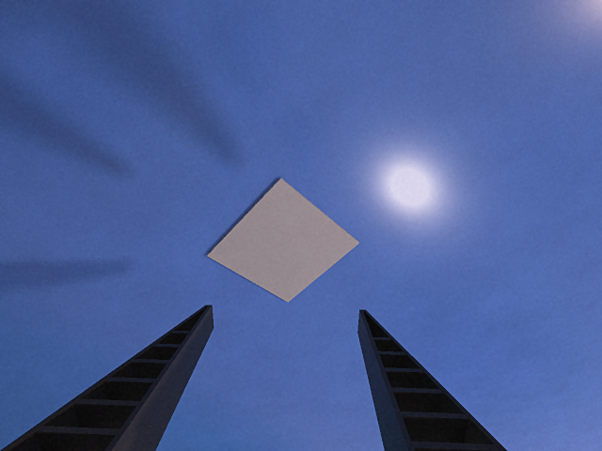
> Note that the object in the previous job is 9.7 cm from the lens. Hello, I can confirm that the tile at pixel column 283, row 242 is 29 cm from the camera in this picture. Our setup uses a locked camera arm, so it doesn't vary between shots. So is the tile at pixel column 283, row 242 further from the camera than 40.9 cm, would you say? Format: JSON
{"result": false}
